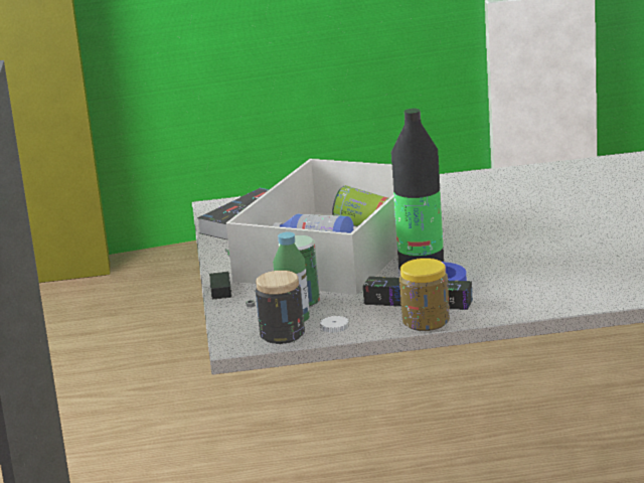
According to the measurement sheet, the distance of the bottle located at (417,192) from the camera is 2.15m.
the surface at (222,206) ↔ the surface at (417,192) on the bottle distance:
0.41m.
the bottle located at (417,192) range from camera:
2.15m.
